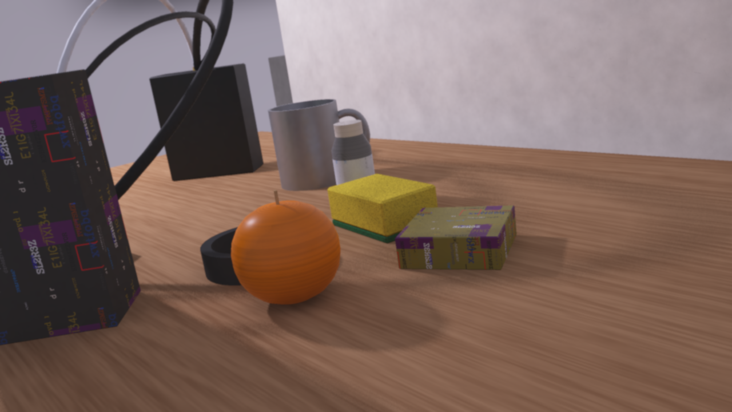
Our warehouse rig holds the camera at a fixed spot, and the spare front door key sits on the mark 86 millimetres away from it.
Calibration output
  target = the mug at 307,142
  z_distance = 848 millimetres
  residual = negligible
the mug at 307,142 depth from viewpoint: 848 millimetres
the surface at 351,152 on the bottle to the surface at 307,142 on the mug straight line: 136 millimetres
